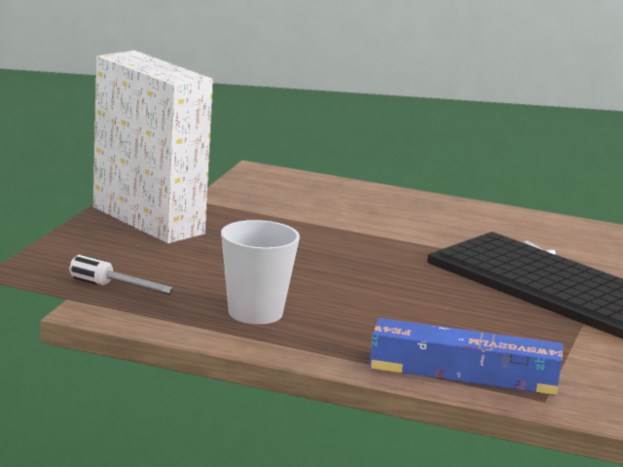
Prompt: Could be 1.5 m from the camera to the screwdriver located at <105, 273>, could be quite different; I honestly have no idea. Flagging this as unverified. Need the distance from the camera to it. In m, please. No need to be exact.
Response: Looks like 1.8 m.

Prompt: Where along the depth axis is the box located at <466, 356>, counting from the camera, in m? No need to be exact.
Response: Depth: 1.6 m.

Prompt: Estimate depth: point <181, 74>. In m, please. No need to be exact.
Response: Estimated at 1.9 m.

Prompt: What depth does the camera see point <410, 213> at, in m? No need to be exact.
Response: Roughly 2.1 m.

